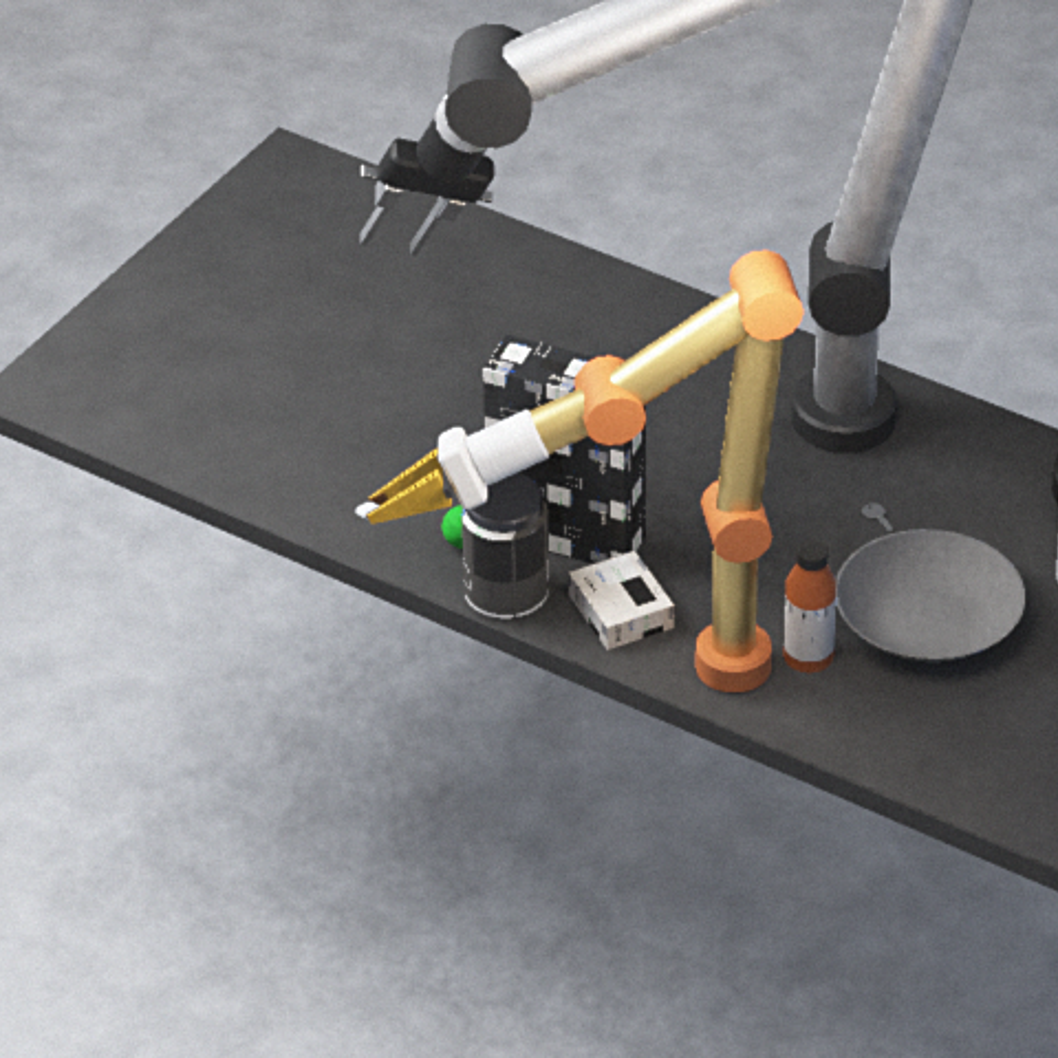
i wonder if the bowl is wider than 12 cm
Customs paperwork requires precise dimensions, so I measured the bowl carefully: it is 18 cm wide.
yep
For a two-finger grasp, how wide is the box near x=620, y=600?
8 cm
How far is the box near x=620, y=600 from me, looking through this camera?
430 cm
